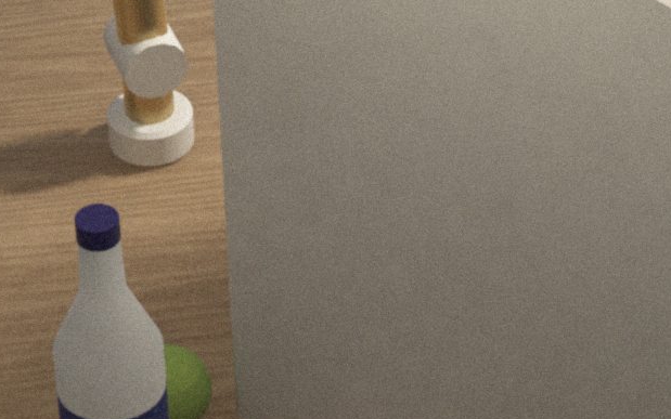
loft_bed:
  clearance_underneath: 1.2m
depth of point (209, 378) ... 2.72m.
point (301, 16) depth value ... 2.43m.
